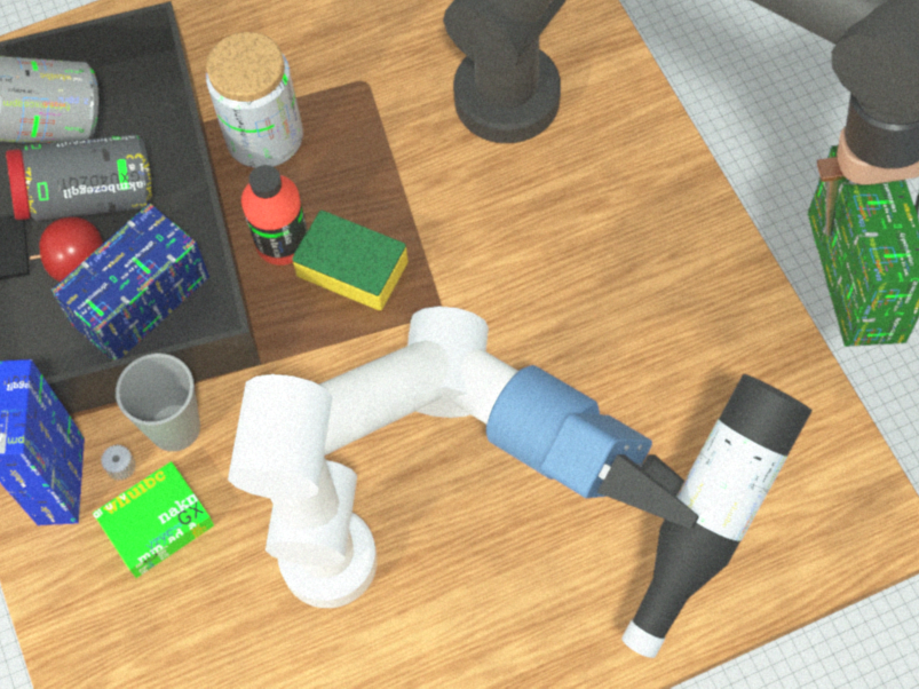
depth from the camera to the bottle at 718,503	1190mm
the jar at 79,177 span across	73mm
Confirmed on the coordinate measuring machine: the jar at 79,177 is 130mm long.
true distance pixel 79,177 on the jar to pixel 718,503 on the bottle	704mm
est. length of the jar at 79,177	130mm
